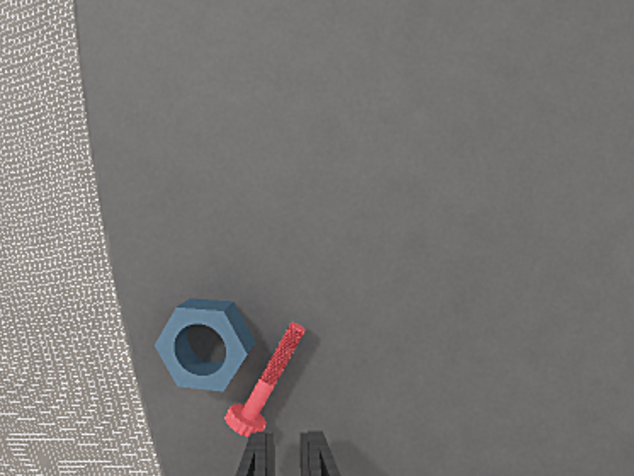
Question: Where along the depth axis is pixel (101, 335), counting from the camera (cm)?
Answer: 79.5

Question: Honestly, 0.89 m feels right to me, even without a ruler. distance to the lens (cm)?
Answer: 79.5

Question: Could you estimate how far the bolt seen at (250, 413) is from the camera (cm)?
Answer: 12.9

